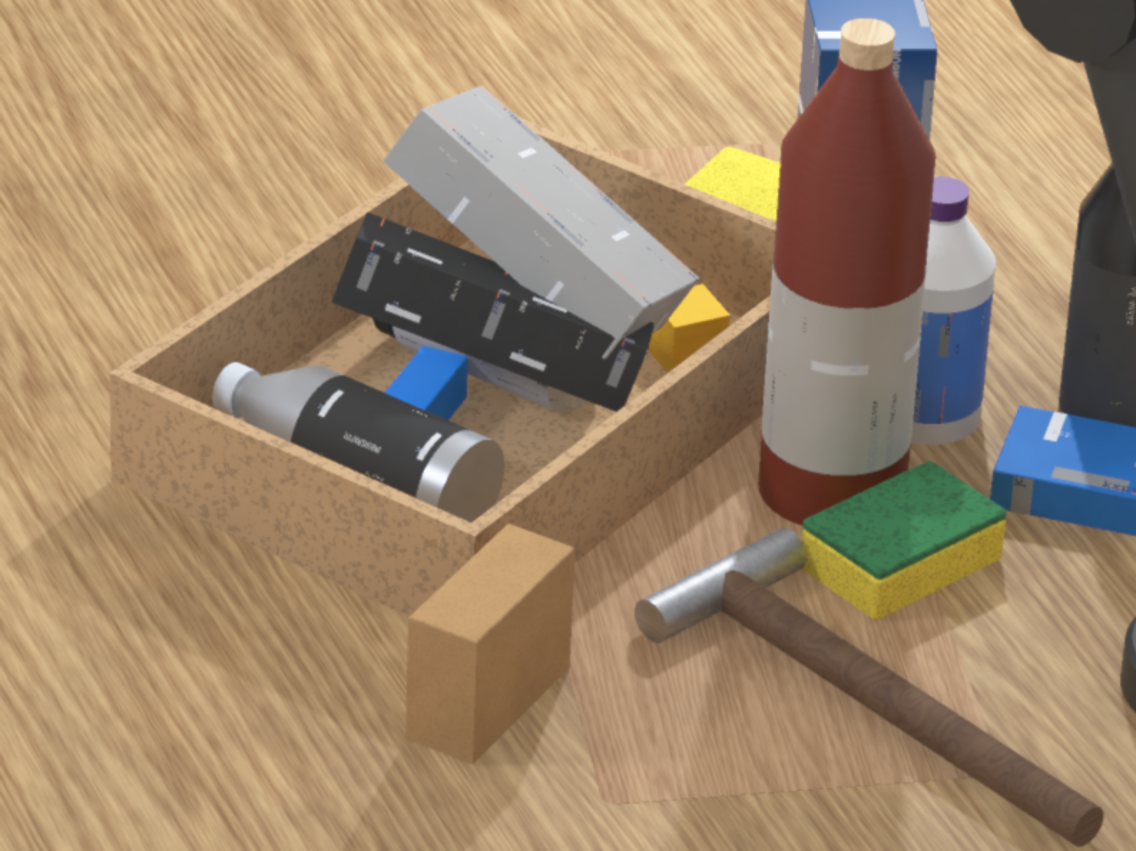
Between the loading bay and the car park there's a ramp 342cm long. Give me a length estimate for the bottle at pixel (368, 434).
That's around 18cm.
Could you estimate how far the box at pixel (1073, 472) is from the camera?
Maybe 311cm.
